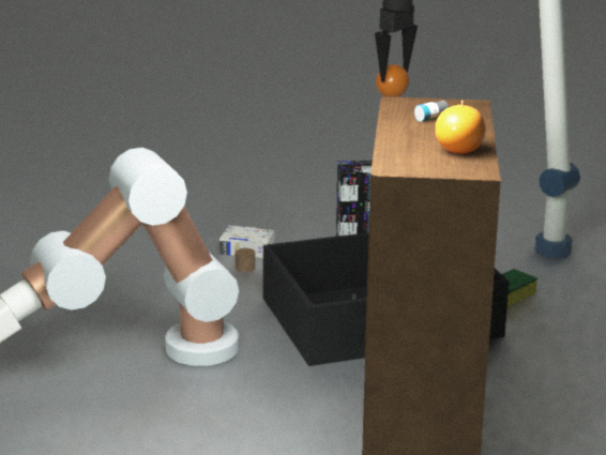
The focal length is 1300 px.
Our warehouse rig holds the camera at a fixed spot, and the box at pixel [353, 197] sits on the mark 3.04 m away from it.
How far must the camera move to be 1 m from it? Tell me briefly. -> Going by the figure you gave, it's 2.04 m.
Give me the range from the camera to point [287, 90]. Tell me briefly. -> The depth is 4.33 m.
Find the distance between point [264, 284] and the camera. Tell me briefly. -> It's 2.84 m away.
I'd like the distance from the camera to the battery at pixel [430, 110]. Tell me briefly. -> The camera is 2.21 m from the battery at pixel [430, 110].
